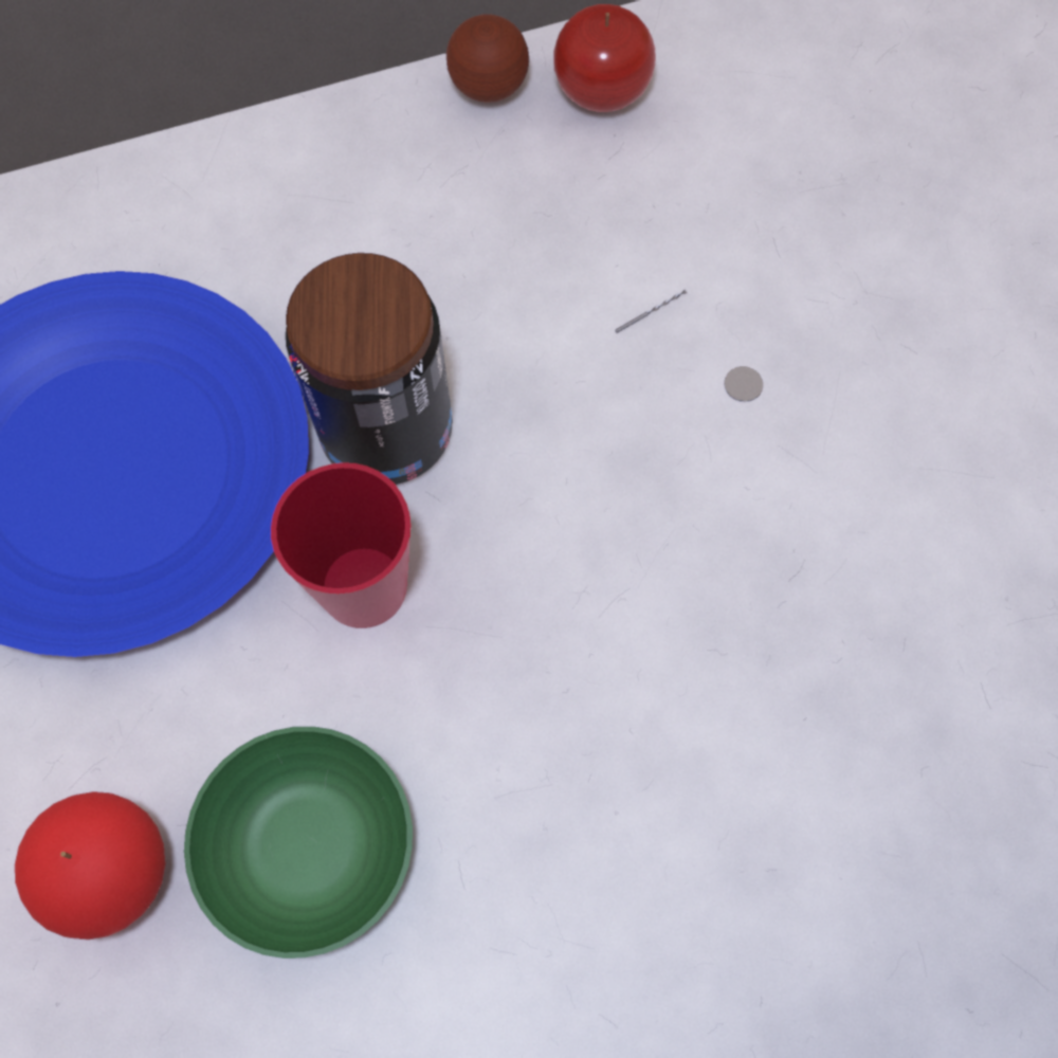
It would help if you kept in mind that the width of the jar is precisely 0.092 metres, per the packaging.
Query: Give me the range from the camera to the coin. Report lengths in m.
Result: Around 0.976 metres.
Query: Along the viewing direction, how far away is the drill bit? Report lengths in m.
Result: Around 0.997 metres.
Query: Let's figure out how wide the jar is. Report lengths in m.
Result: 0.092 metres.
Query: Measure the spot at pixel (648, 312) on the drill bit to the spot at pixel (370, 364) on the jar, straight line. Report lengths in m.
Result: Around 0.276 metres.
